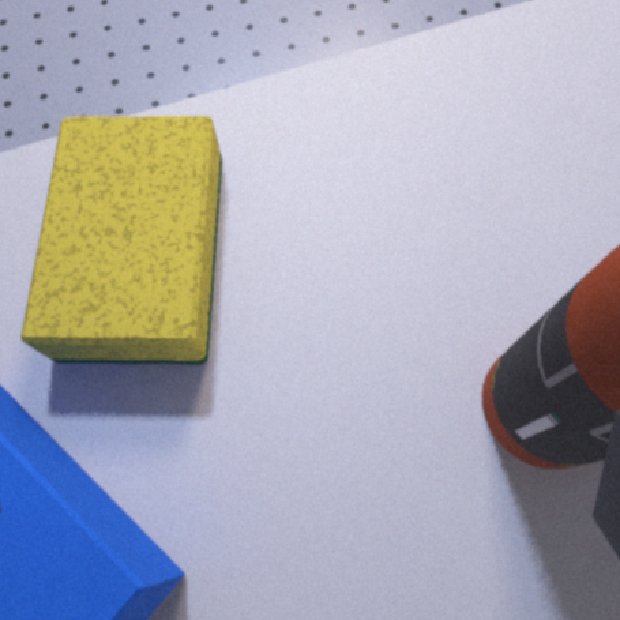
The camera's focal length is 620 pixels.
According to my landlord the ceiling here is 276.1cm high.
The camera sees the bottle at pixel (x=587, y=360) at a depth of 14.2cm.
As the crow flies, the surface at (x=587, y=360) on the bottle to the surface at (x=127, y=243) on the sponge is 15.3cm.
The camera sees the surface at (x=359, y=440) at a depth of 22.4cm.
